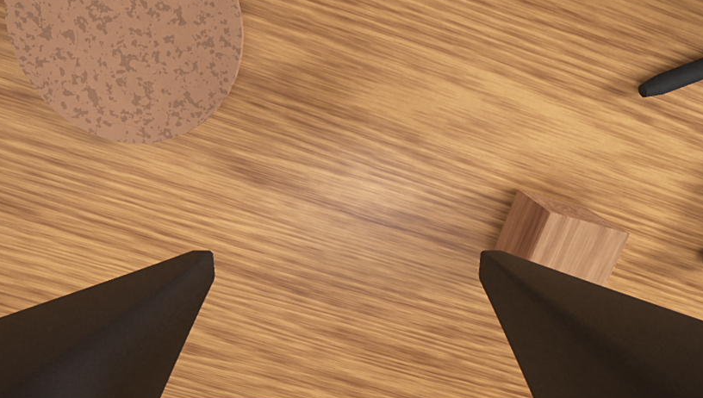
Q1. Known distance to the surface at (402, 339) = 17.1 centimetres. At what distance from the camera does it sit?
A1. 17.1 centimetres.

